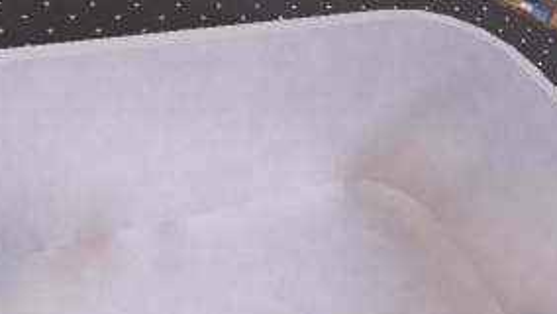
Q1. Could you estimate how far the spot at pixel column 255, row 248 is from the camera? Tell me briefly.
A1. Maybe 20.4 cm.

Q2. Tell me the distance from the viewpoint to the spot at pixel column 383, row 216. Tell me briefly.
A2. 22.2 cm.

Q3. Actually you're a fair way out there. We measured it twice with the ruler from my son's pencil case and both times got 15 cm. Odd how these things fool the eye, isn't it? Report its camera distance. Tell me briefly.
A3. According to the information above, 15 cm.

